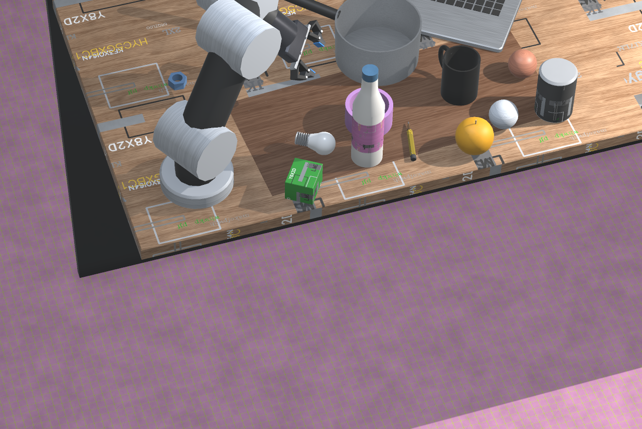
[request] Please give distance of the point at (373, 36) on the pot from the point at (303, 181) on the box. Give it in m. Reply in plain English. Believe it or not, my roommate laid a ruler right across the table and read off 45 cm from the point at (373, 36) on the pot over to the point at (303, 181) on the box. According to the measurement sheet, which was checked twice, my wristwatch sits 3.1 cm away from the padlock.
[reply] Straight-line distance, the point at (373, 36) on the pot to the point at (303, 181) on the box: 0.45 metres.
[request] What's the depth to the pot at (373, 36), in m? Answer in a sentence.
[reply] The pot at (373, 36) has a depth from the camera of 4.29 metres.
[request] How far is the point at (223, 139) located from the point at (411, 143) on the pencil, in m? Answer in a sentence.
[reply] In the real scene, the point at (411, 143) on the pencil and the point at (223, 139) are separated by 0.4 metres, point to point.
